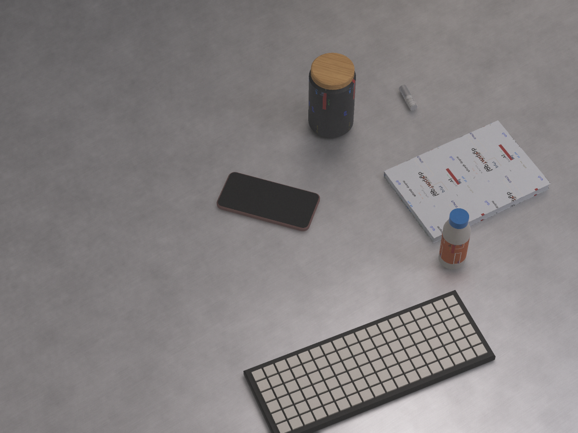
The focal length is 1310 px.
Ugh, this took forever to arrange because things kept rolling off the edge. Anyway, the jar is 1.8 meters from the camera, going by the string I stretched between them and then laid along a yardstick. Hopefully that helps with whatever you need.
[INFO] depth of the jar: 1.8 meters.
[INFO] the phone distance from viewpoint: 1.8 meters.
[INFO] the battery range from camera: 1.9 meters.
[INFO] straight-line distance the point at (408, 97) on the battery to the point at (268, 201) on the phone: 0.3 meters.
